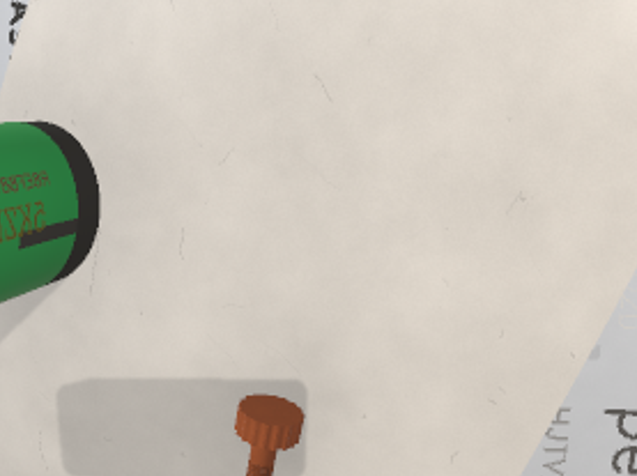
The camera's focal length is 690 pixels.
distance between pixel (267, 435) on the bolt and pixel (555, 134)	14 cm
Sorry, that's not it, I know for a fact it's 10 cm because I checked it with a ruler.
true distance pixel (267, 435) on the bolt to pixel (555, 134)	10 cm
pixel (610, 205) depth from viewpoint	15 cm
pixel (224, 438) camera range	19 cm
